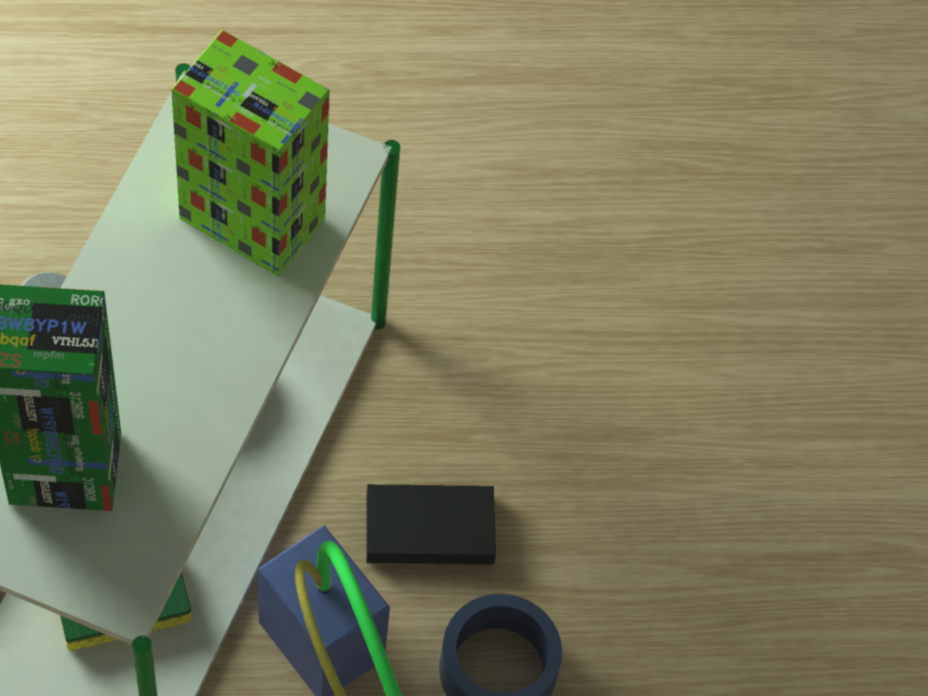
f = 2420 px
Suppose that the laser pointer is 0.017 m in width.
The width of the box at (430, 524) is 0.07 m.
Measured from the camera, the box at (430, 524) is 2.06 m away.
